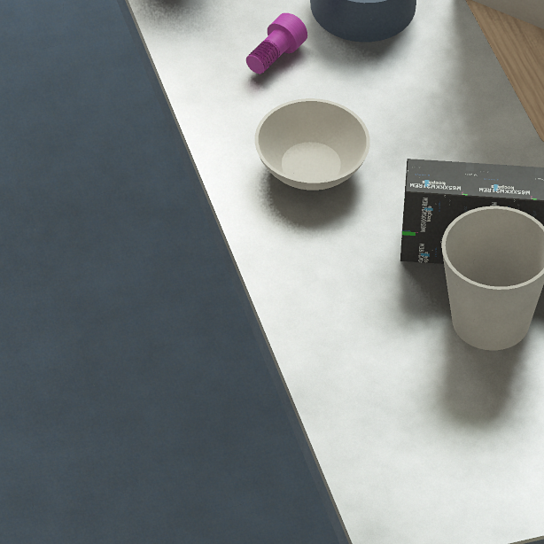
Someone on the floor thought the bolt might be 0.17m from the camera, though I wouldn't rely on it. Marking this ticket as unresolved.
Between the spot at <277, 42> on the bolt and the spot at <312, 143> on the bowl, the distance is 0.1m.
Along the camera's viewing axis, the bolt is 4.27m out.
